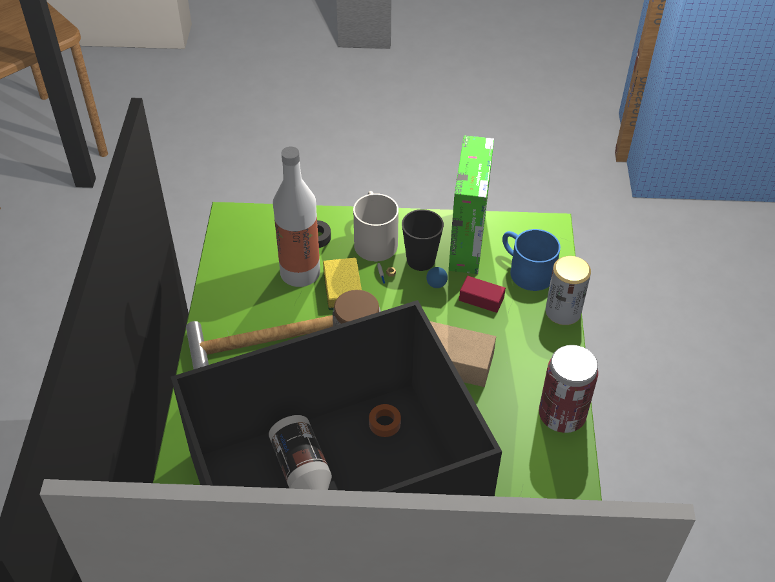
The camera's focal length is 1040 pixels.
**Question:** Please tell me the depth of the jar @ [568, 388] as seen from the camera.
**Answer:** about 1.65 m

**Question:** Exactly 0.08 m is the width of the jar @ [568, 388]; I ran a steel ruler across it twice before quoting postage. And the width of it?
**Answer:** 0.08 m

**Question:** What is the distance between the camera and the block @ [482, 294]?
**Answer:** about 1.91 m

